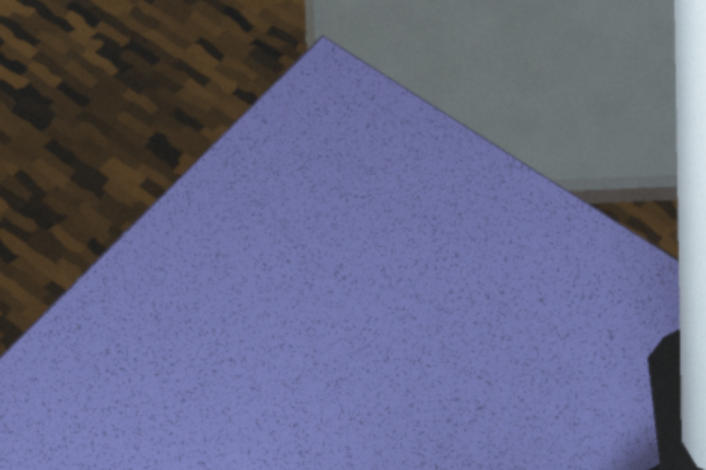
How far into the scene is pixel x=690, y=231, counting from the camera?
53.8 centimeters
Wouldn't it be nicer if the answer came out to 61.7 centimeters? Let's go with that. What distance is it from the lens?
53.8 centimeters
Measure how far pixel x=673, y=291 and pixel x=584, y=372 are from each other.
5.9 centimeters
